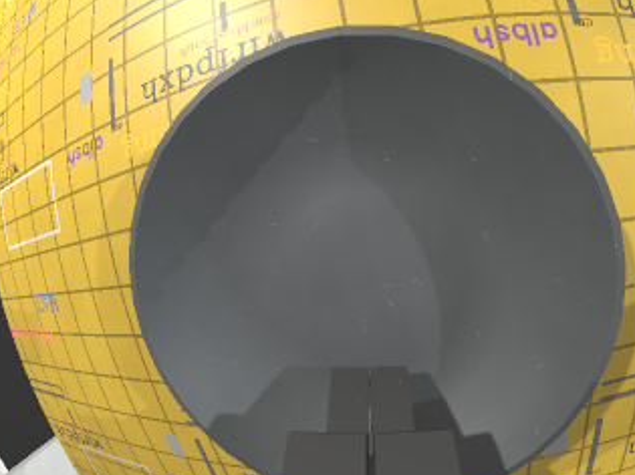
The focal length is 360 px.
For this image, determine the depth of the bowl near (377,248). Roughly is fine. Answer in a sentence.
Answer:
Along the camera's viewing axis, the bowl near (377,248) is 13 centimeters out.
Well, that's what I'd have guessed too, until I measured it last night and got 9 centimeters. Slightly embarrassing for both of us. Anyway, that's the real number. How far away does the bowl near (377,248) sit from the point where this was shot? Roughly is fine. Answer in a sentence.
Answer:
Along the camera's viewing axis, the bowl near (377,248) is 9 centimeters out.
